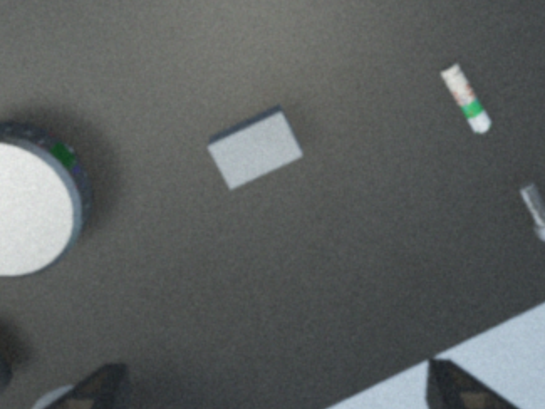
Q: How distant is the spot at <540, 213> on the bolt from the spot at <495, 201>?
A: About 2.8 centimeters apart.
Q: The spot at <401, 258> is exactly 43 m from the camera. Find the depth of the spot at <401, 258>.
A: About 42.6 centimeters, going by the photo. Is 43 m a typo?
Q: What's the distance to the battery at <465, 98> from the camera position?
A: About 37.8 centimeters from the camera.
